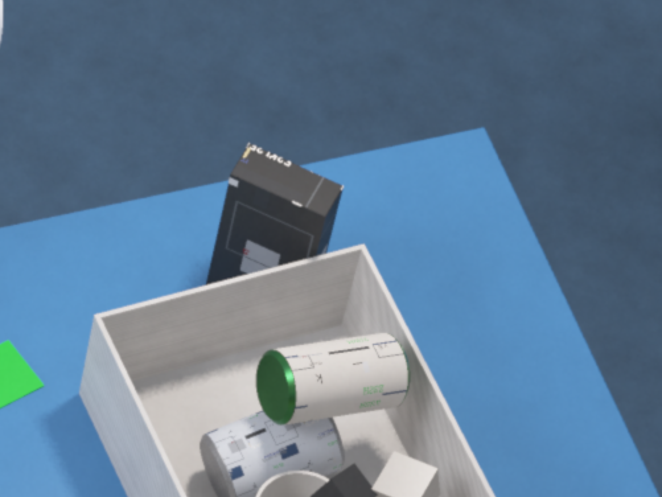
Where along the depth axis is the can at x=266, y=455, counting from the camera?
Close to 4.27 m.

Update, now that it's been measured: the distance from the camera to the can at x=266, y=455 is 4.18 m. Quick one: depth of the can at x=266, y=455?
It's 4.18 m away.

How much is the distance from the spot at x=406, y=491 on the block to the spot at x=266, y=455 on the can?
0.13 m

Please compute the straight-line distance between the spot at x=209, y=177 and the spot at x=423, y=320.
I get 1.06 m.

